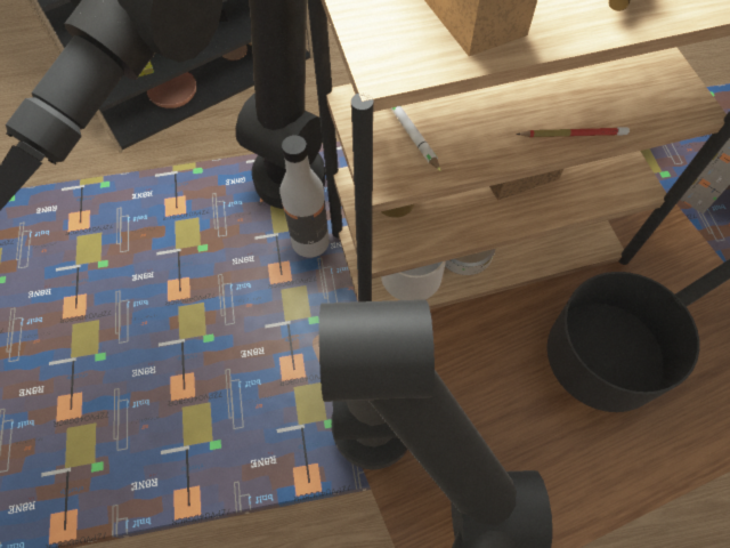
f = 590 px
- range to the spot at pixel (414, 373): 46.5 cm
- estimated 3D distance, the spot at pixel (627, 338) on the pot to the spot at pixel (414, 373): 51.1 cm
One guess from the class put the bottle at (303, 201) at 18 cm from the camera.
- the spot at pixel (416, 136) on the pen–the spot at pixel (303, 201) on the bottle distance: 22.4 cm
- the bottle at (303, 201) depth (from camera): 79 cm
